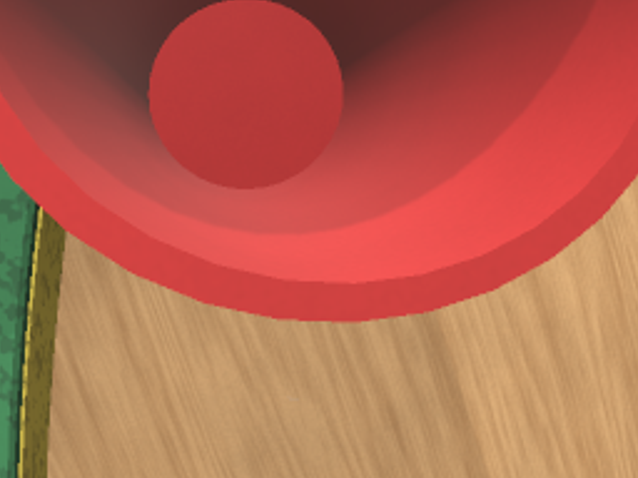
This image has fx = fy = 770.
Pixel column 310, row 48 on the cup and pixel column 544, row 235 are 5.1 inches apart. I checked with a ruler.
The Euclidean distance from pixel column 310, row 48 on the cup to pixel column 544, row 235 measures 5.1 inches.
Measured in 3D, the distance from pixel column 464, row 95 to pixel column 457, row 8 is 0.7 inches.
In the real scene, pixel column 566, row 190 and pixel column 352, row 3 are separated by 4.1 inches, point to point.
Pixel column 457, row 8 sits 5 inches from the camera.
